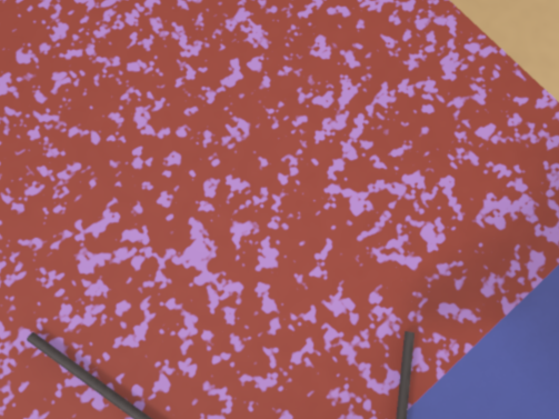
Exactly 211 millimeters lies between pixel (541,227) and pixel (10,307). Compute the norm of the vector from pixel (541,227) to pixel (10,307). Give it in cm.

21.1 centimetres

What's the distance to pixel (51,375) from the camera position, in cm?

roughly 23.7 centimetres

